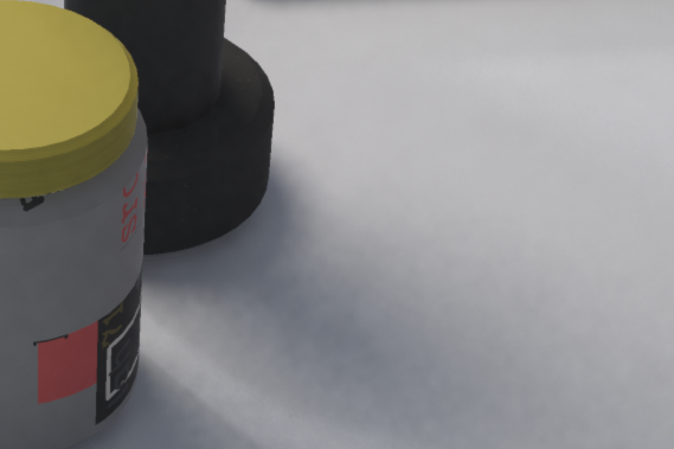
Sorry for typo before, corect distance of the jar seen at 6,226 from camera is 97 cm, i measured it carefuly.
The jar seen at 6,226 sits 97 cm from the camera.
